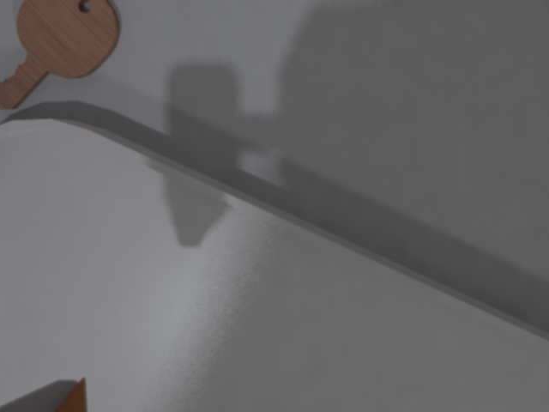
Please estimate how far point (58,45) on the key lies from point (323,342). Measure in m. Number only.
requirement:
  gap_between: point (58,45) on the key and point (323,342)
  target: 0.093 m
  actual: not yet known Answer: 0.119
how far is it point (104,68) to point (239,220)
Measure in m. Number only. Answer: 0.061
